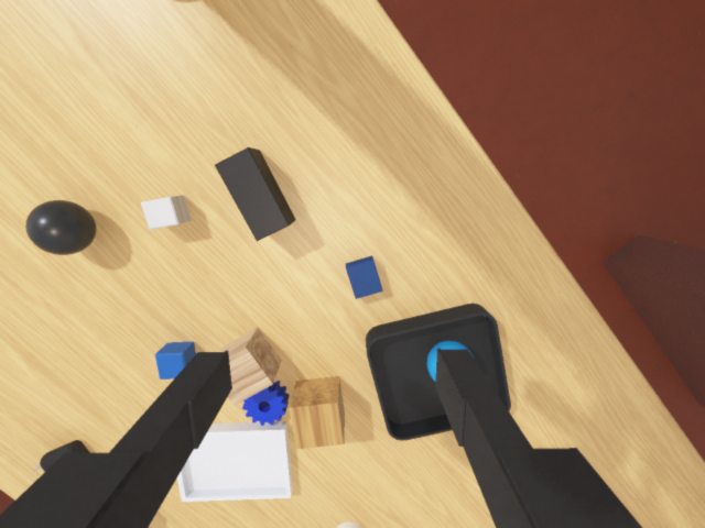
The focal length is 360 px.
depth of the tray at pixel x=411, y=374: 33.3 centimeters
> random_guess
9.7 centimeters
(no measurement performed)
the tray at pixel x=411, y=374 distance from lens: 33.3 centimeters
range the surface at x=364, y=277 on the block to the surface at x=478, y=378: 17.2 centimeters
